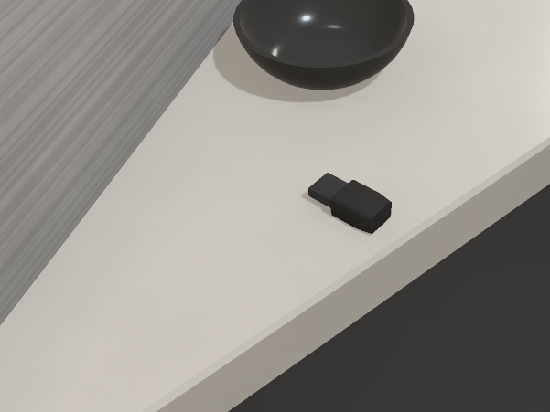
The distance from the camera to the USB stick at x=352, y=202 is 34.2 cm.
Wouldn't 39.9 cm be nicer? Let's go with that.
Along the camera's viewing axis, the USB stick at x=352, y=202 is 34.2 cm out.
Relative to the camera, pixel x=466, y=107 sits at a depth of 39.8 cm.
